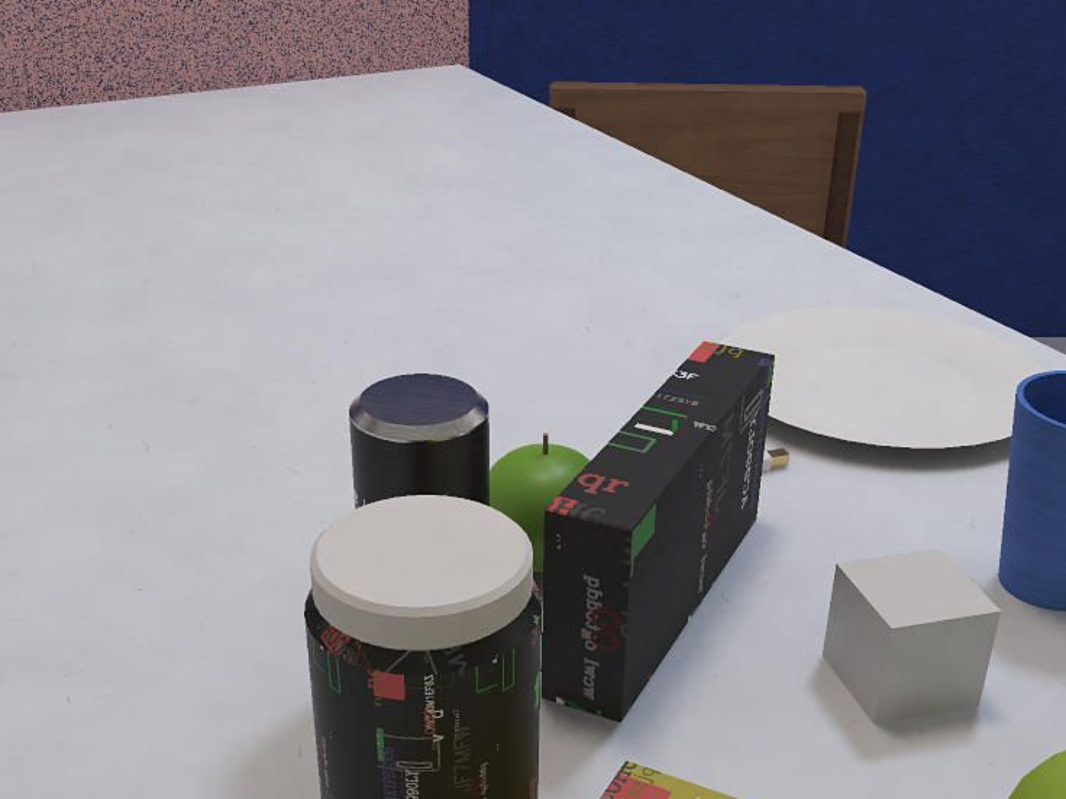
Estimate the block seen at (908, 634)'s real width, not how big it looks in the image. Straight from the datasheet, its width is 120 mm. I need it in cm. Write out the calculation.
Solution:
Actual span ≈ 12.0 cm, as given
Answer: 12.0 cm
